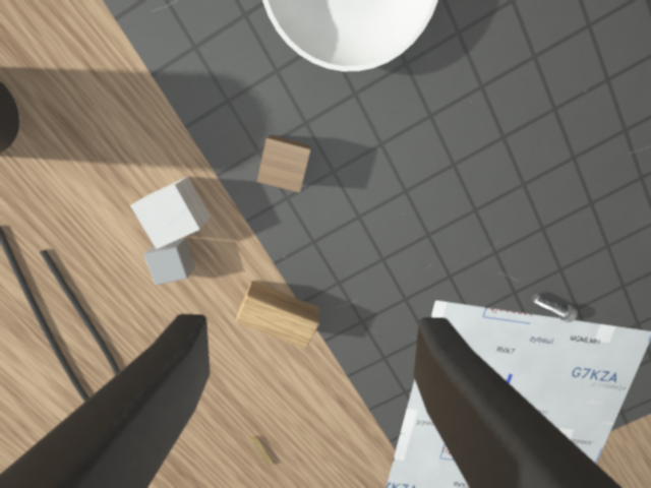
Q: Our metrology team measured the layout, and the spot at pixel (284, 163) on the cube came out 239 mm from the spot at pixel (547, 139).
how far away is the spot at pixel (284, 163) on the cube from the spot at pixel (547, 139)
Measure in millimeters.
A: 239
